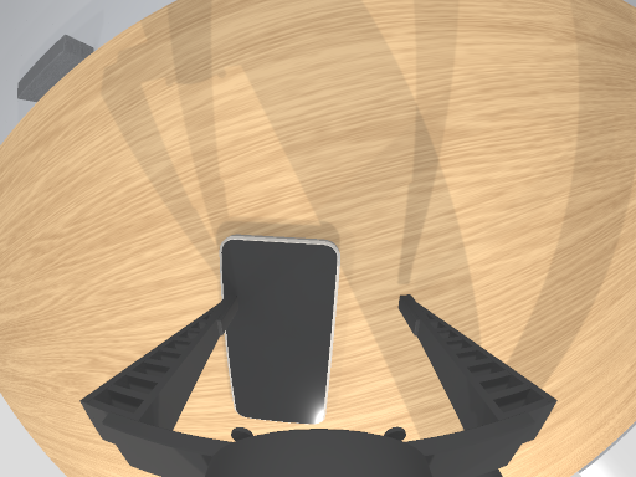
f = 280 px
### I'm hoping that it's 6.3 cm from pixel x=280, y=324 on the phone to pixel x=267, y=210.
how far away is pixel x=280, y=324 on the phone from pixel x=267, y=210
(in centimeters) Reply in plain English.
The 3D distance between pixel x=280, y=324 on the phone and pixel x=267, y=210 comes to 7.4 cm.

